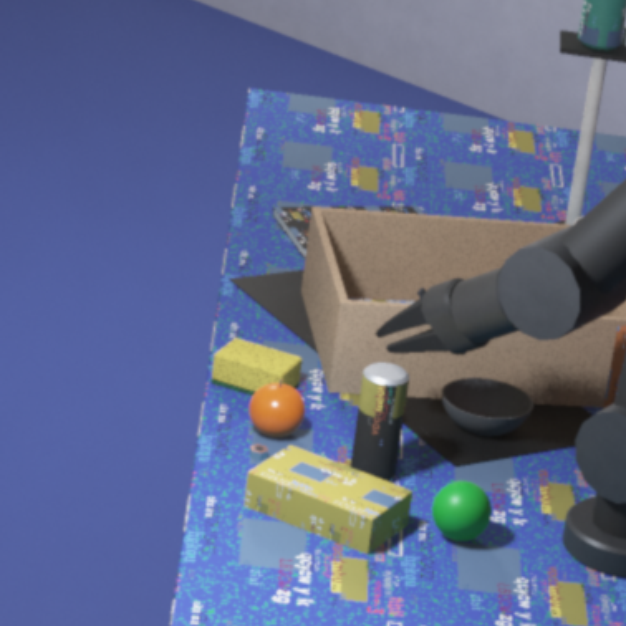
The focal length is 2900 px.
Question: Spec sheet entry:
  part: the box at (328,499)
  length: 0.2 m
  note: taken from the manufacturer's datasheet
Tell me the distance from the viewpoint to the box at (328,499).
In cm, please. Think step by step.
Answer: True size ≈ 20.0 cm (as stated)
Opposite edges: (252, 470), (402, 527)
Size in pixels = sqrt((402 - 252)^2 + (527 - 470)^2) = 160 px
Distance = focal length * true size / size in pixels = 2900 * 20.0 / 160 = 362.5 cm
